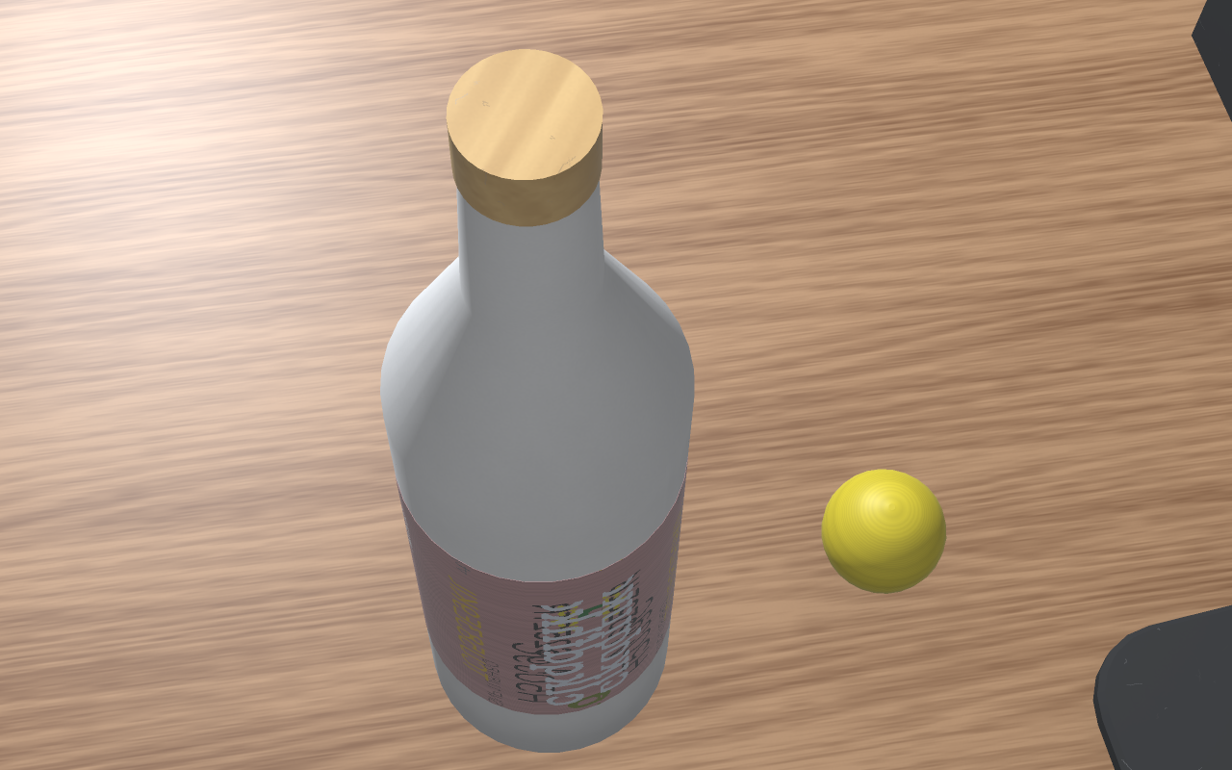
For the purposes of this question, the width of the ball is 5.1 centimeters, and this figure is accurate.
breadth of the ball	5.1 centimeters
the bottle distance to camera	60.3 centimeters
